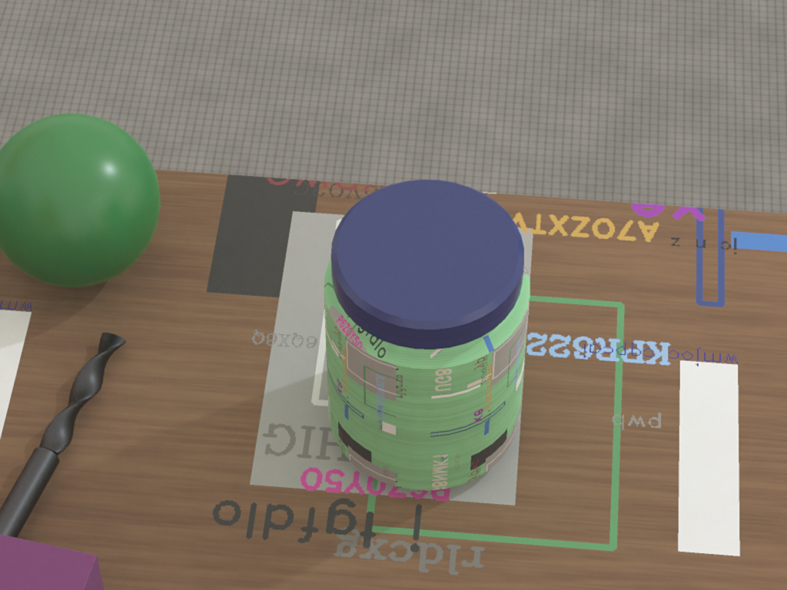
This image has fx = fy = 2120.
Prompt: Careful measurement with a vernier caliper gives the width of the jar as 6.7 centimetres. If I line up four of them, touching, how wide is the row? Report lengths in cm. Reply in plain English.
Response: That comes to 26.8 cm.

